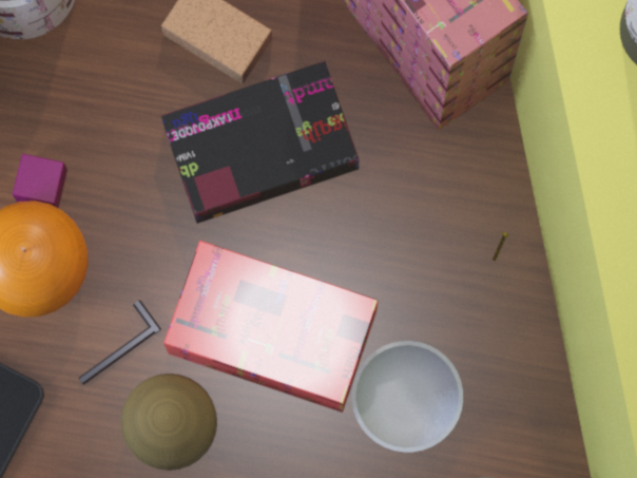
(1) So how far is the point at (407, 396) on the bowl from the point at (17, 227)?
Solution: Around 0.3m.
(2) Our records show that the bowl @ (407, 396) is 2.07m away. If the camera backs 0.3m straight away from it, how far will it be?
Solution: That would be 2.37m.
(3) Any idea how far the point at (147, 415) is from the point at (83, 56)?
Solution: It comes to 0.28m.
